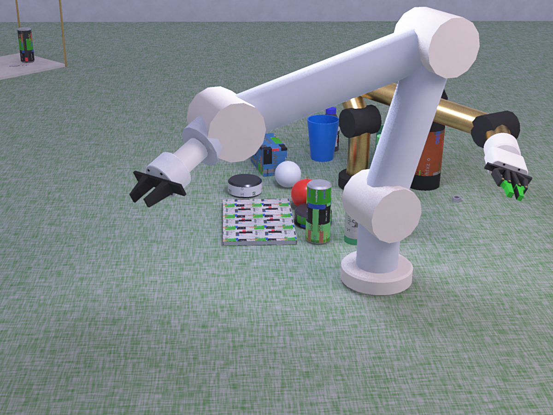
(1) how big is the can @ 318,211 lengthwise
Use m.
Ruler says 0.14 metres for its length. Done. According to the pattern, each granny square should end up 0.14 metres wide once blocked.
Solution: 0.14
